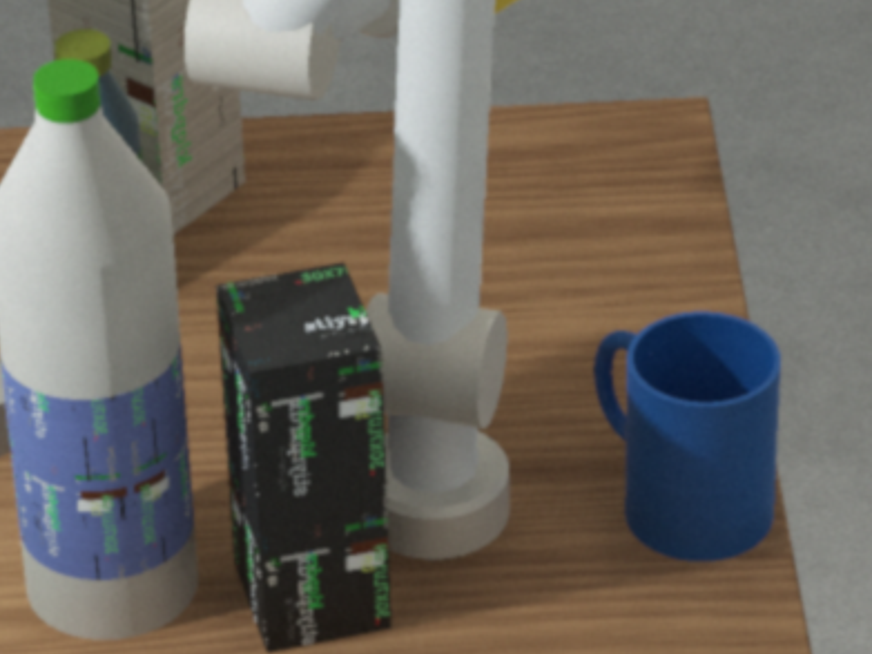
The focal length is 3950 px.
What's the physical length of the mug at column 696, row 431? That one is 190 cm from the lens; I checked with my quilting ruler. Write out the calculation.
Distance ≈ 190.0 cm (as stated)
Edges: (686, 313), (686, 559)
Apparent size = 559 - 313 = 246 px
Actual size = distance × apparent size / focal length = 190.0 × 246 / 3950 = 11.8 cm
